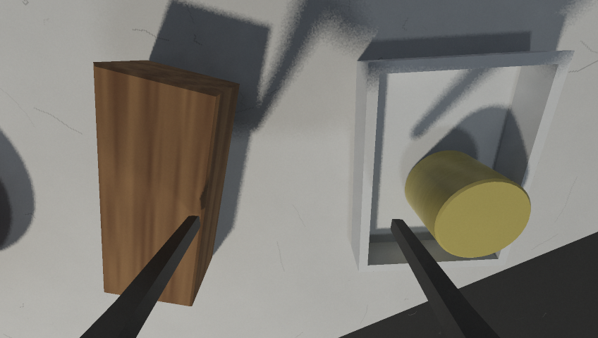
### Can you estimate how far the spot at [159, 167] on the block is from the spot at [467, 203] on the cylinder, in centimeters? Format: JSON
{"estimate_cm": 11.8}

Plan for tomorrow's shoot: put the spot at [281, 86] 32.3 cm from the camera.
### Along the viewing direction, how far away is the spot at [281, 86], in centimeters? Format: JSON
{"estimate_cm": 12.2}

